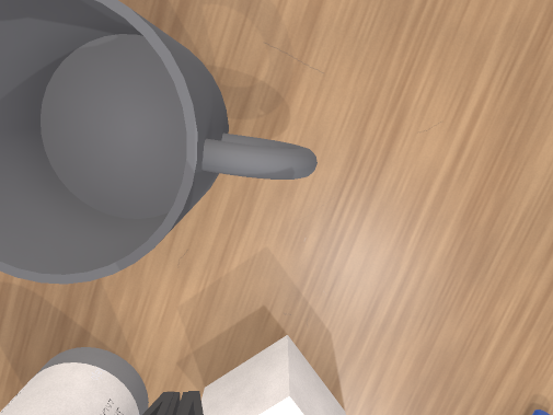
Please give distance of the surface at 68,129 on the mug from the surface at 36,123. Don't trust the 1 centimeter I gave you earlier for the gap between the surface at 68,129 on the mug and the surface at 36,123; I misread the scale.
about 1.3 centimeters
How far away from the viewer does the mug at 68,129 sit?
about 20.5 centimeters
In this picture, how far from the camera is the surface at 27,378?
about 23.3 centimeters
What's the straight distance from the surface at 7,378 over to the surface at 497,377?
about 24.6 centimeters
